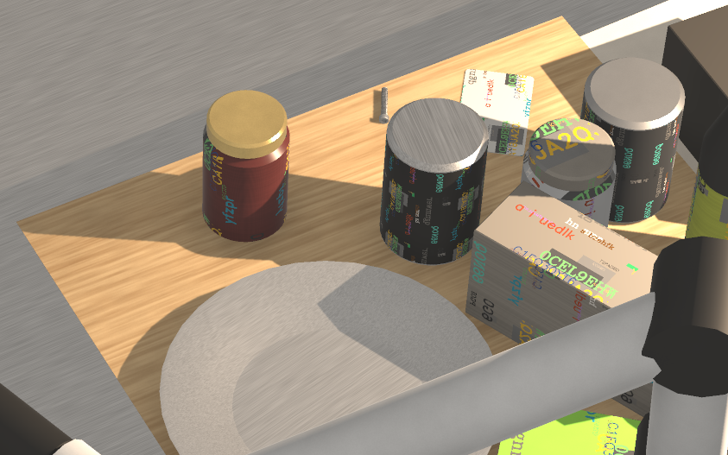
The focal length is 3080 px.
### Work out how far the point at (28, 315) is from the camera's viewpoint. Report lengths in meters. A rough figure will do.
3.2

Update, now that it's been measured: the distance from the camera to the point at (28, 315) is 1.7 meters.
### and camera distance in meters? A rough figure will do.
1.7

